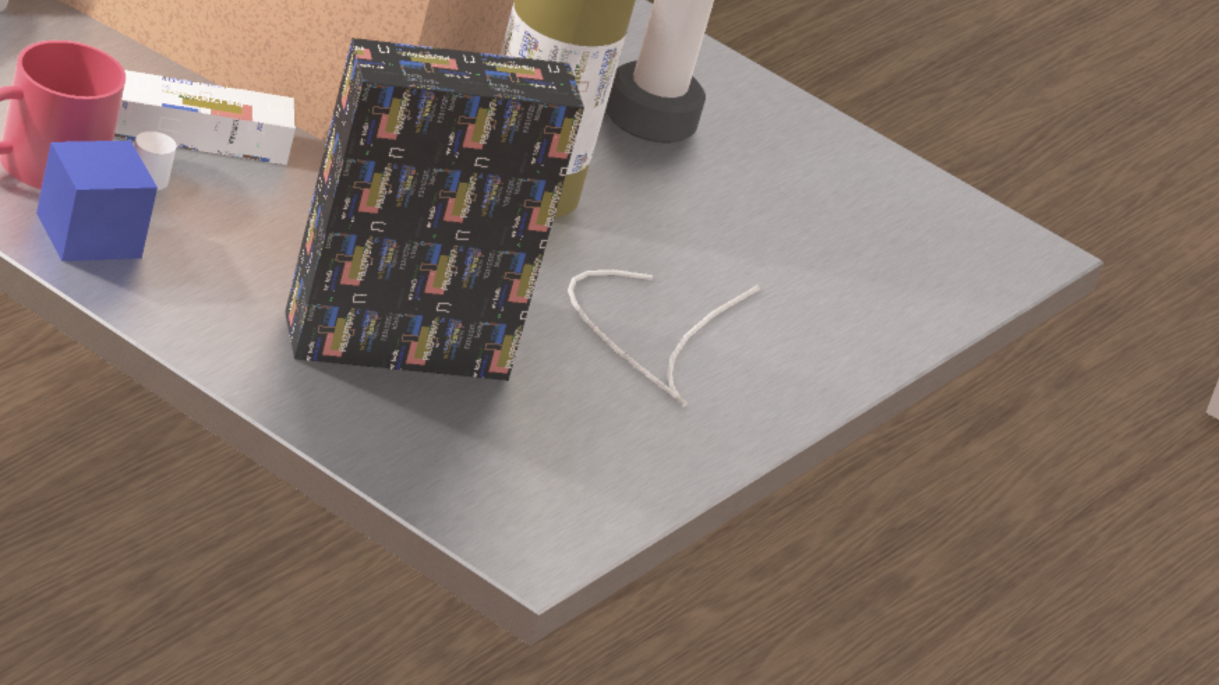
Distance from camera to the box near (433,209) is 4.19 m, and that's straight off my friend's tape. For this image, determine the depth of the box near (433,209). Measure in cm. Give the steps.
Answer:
Depth = 419.0 cm, as given
No estimate is needed, so the answer is 419.0 cm.
